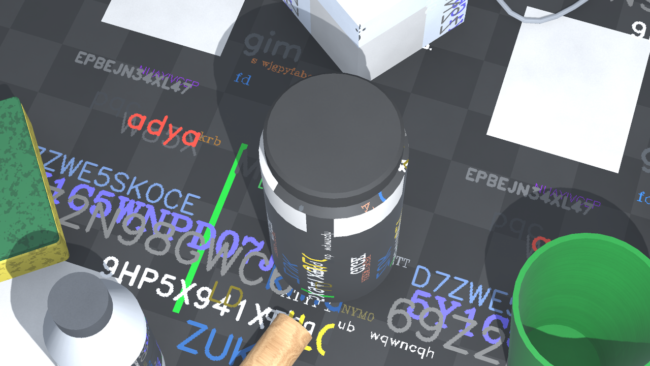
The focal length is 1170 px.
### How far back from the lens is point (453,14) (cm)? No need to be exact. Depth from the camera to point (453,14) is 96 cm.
96 cm

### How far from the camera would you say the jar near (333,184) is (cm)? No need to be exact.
71 cm

